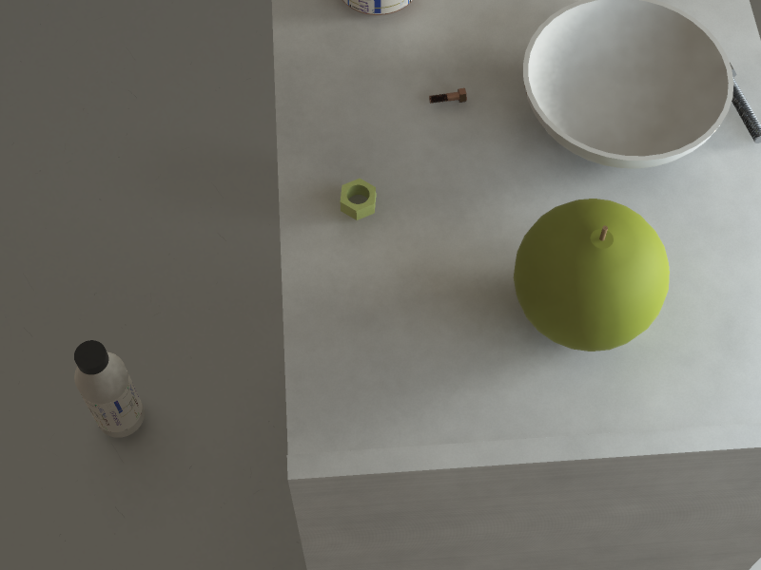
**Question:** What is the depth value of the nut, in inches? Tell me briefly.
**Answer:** Looks like 26.9 inches.

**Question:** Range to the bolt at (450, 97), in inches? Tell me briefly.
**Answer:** The depth is 28.1 inches.

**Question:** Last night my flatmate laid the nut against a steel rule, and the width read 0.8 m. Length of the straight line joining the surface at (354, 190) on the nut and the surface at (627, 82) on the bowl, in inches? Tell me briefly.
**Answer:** About 7.1 inches.

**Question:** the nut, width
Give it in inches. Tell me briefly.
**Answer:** It looks closer to 0.8 inches, so I'd double-check that 0.8 m.

